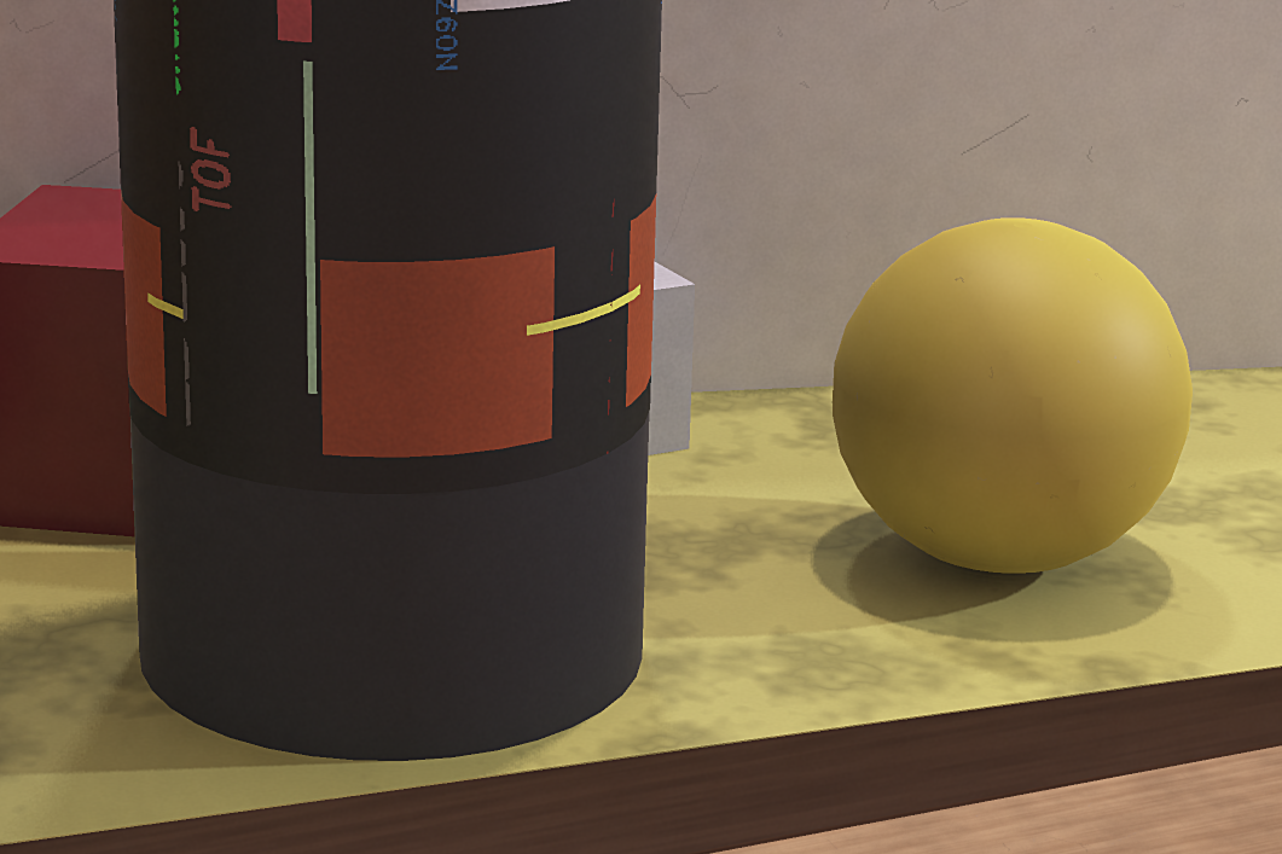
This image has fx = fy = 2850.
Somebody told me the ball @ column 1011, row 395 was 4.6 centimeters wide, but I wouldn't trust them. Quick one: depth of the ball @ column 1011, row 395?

42.9 centimeters

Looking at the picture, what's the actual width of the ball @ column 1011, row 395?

5.5 centimeters

